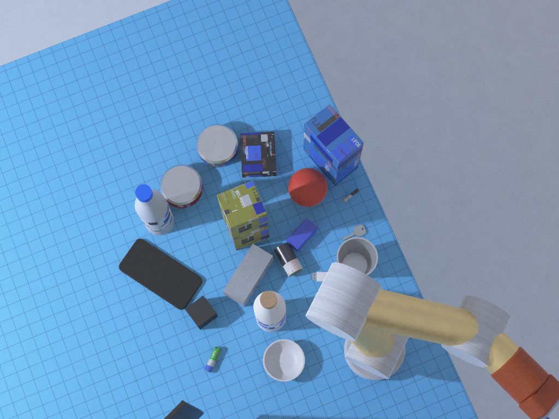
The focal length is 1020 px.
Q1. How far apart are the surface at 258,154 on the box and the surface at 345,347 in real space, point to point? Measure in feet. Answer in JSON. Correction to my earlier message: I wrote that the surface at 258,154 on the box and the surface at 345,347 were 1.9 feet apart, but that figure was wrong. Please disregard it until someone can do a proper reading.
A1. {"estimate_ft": 1.4}

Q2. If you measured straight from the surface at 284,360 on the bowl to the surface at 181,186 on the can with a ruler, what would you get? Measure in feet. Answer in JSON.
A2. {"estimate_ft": 1.3}

